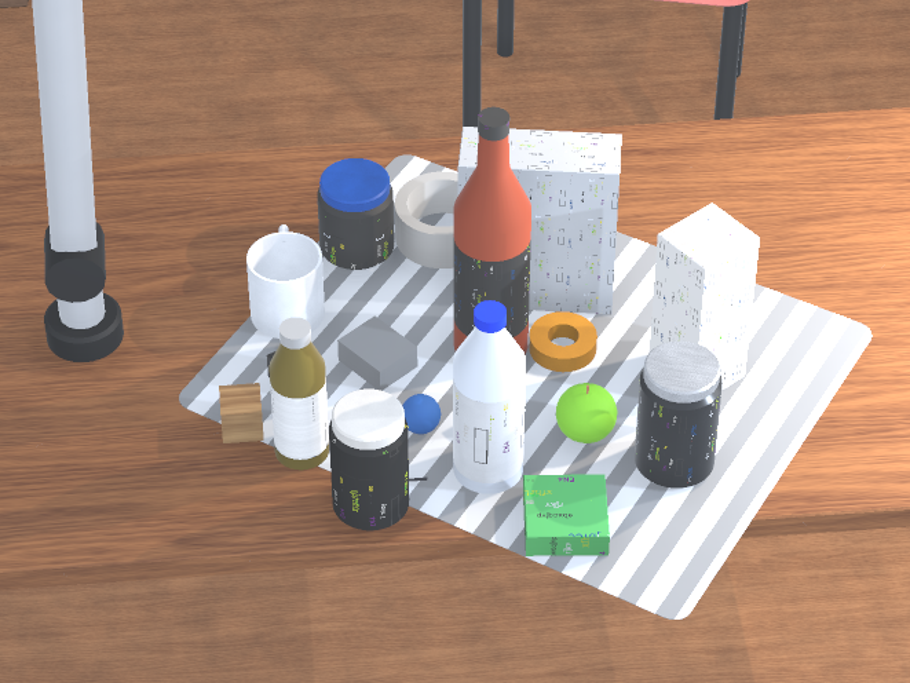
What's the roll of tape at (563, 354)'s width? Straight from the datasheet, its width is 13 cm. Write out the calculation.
Actual span ≈ 13.0 cm (given)
No estimate is needed, so the answer is 13.0 cm.
